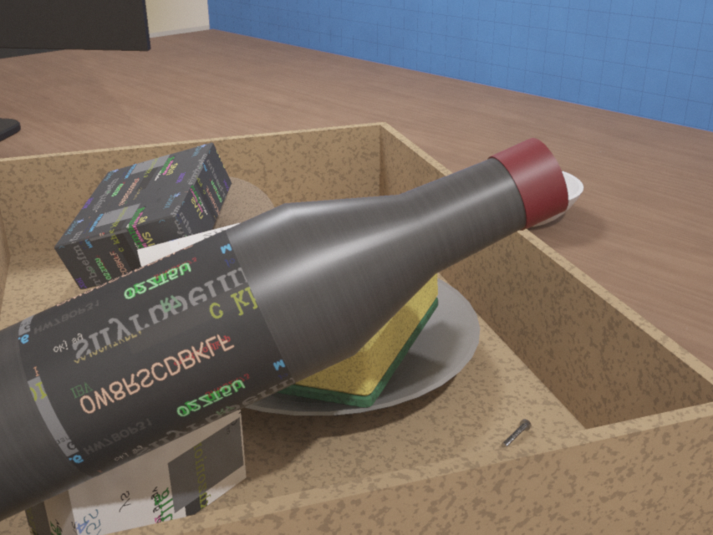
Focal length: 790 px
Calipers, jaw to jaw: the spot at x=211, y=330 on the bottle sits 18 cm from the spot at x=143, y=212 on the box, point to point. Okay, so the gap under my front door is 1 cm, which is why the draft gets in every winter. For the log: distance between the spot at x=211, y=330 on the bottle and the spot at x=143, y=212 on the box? 18 cm, as you mentioned.
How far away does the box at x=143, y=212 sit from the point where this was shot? The camera is 41.5 cm from the box at x=143, y=212.
